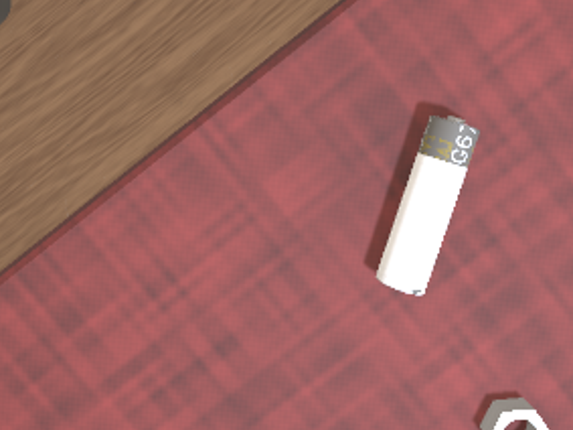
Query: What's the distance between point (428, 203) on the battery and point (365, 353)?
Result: 53 mm
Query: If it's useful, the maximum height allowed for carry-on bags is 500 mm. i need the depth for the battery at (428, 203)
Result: 231 mm
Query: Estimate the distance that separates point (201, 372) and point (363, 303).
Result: 54 mm
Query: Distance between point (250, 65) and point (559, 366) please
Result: 954 mm
